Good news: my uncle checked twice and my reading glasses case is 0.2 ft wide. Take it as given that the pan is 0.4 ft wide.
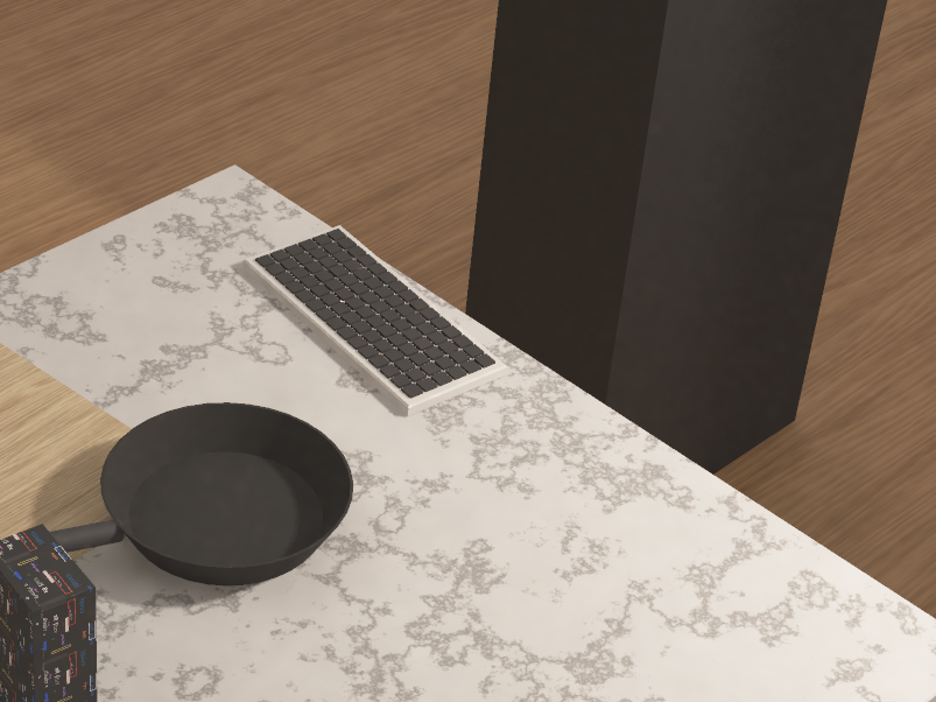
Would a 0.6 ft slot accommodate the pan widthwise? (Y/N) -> Y.
